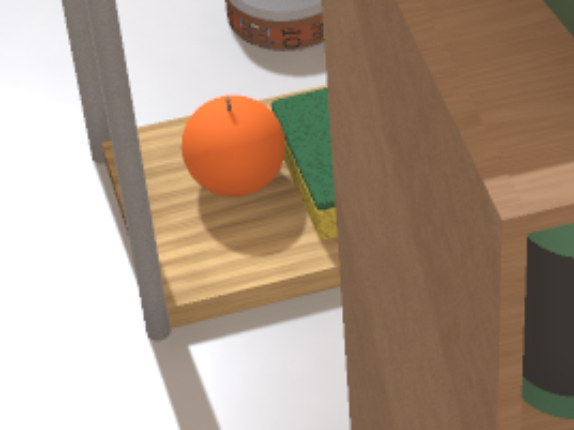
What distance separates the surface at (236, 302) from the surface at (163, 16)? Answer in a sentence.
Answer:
Measured point to point, the surface at (236, 302) and the surface at (163, 16) are 292 millimetres apart.
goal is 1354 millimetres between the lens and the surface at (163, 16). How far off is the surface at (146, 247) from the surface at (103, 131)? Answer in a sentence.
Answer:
In the real scene, the surface at (103, 131) and the surface at (146, 247) are separated by 171 millimetres, point to point.
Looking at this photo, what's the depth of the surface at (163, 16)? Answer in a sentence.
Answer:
The camera sees the surface at (163, 16) at a depth of 1344 millimetres.
